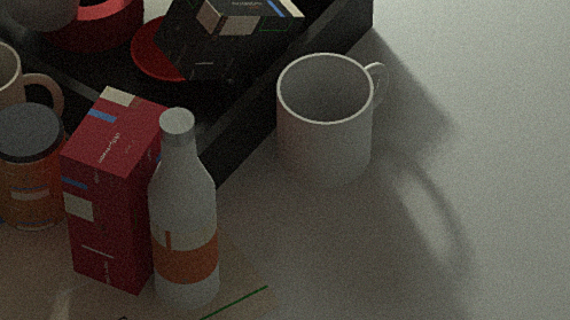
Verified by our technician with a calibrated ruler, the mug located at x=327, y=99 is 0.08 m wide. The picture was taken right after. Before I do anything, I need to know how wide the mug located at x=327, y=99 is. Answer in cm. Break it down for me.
Real size ≈ 8.0 cm (your figure)
No estimate is needed, so the answer is 8.0 cm.
